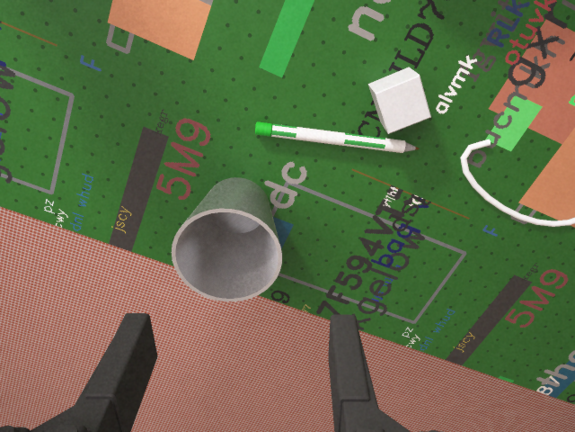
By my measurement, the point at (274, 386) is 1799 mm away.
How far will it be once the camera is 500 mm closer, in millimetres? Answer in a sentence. That comes to 1299 mm.
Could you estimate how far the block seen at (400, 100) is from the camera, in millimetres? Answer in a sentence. The distance between the lens and the block seen at (400, 100) is 331 mm.
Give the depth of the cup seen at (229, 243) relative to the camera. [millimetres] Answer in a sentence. The depth of the cup seen at (229, 243) is 404 mm.
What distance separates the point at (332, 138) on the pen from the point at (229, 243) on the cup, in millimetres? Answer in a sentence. The distance from the point at (332, 138) on the pen to the point at (229, 243) on the cup is 130 mm.
